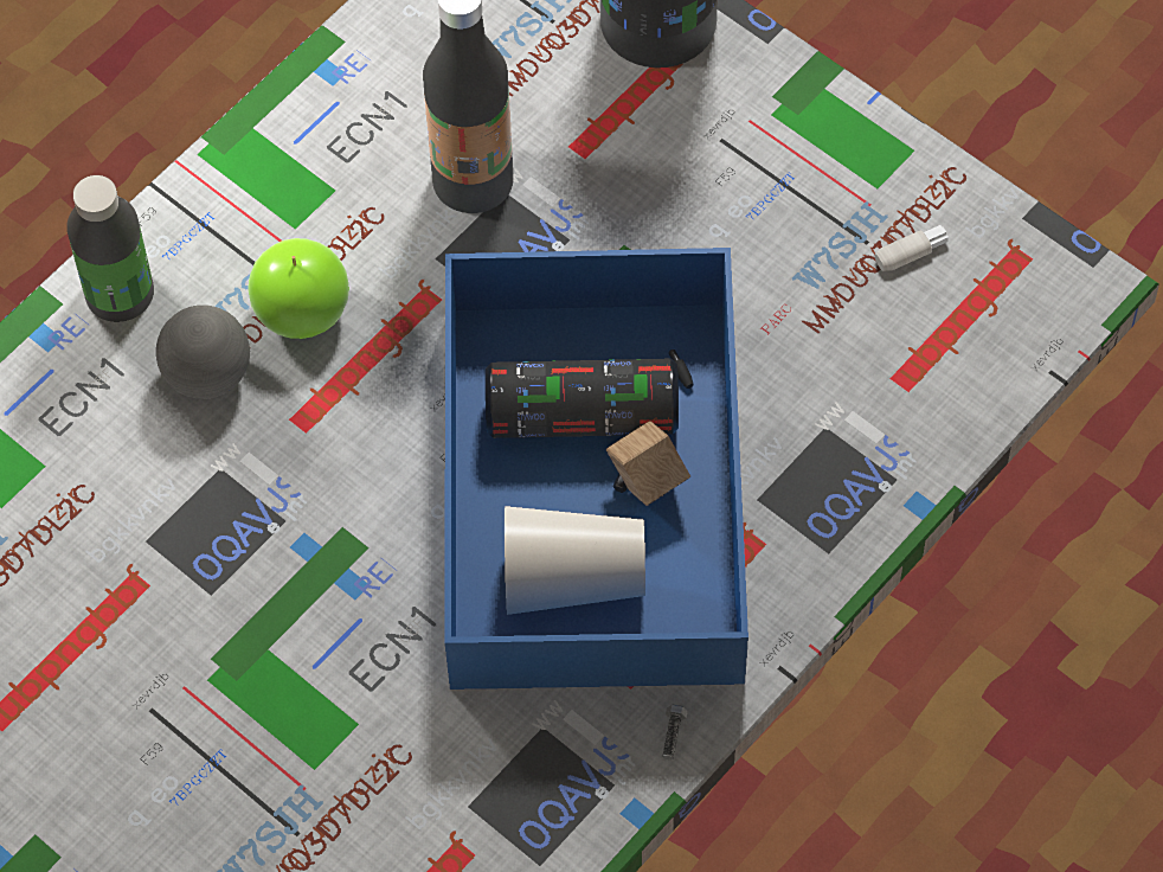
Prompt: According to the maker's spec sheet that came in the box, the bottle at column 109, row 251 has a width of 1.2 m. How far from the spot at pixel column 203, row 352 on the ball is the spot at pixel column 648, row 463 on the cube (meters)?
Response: The distance is about 0.32 m.

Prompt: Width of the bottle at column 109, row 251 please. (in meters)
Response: 1.2 m can't be right. It looks like about 0.05 m.

